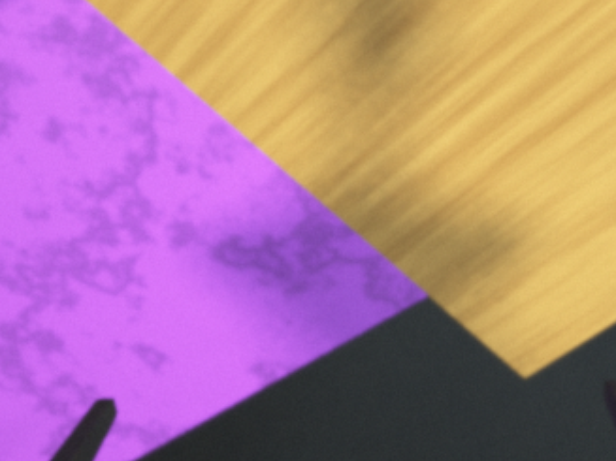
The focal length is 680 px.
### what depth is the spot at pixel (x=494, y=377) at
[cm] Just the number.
158.2

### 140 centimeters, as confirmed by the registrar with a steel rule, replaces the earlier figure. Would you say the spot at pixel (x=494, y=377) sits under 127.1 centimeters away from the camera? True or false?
False

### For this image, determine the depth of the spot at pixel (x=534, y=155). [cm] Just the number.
21.4

